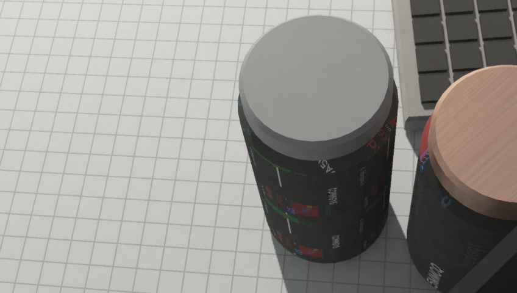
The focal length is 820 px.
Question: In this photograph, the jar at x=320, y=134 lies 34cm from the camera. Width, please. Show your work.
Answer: Depth = 34.0 cm (as stated)
Edge pixels: (248, 154), (396, 122)
Apparent span = √((396 − 248)² + (154 − 122)²) = 151 px
True span = depth × apparent span / focal length = 34.0 × 151 / 820 = 6.3 cm
